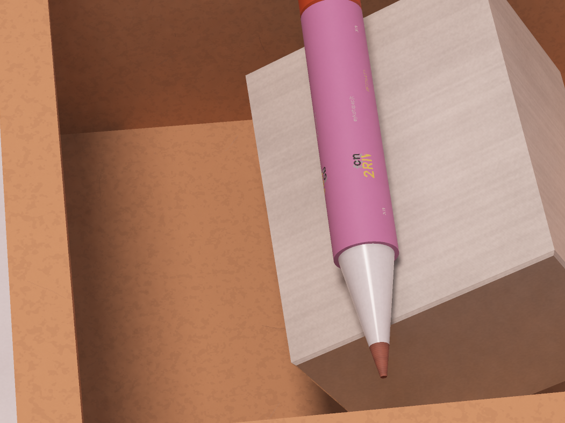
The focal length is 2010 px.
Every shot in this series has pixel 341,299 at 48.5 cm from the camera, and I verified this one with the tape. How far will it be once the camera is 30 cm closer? 18.5 cm
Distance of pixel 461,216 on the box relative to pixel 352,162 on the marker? 2.9 cm
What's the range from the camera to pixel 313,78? 49.7 cm
